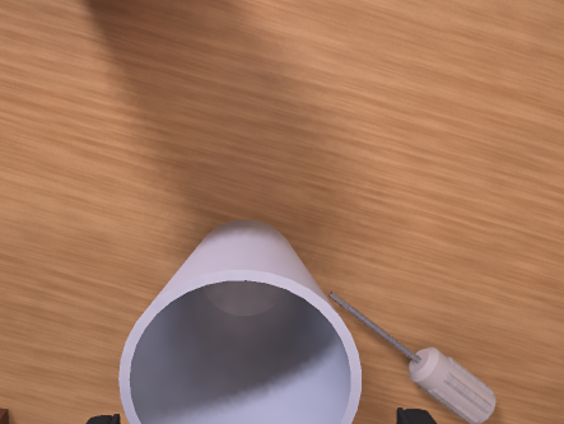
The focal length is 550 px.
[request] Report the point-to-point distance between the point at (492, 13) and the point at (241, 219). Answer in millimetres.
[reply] The distance from the point at (492, 13) to the point at (241, 219) is 134 millimeters.
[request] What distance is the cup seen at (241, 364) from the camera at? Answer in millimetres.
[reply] Measured from the camera, the cup seen at (241, 364) is 214 millimeters away.
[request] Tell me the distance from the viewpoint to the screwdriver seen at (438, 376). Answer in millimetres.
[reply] The screwdriver seen at (438, 376) is at a depth of 245 millimeters.
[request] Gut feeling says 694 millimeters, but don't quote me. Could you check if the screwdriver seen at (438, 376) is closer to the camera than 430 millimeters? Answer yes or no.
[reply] Yes.
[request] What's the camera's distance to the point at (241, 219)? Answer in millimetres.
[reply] The depth of the point at (241, 219) is 245 millimeters.
